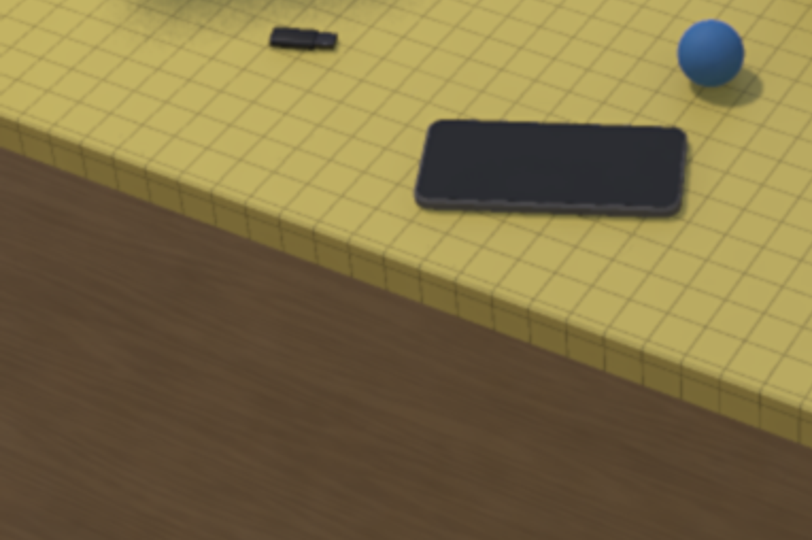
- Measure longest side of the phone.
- roughly 0.5 feet
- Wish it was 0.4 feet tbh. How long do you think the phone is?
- roughly 0.5 feet
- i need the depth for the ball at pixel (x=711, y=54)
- roughly 5 feet
